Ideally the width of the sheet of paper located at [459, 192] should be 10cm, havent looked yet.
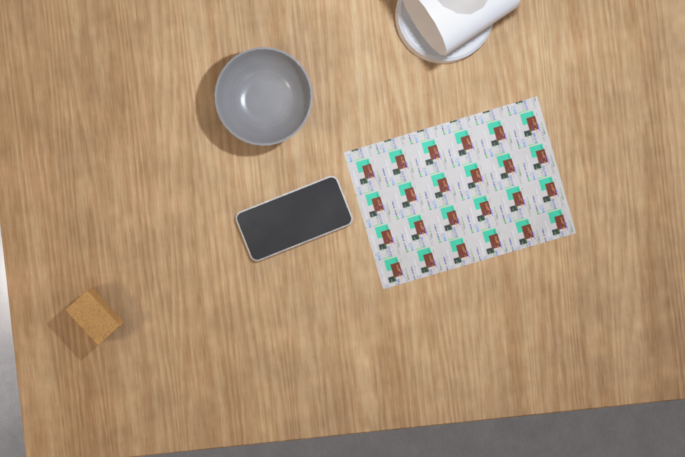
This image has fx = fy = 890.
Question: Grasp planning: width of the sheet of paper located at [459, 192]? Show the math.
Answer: Distance ~ 131.2 cm
Opposite edges: (440, 124), (480, 261)
Apparent size = sqrt((480 - 440)**2 + (261 - 124)**2) = 143 px
Actual size = distance * apparent size / focal length = 131.2 * 143 / 890 = 21.1 cm
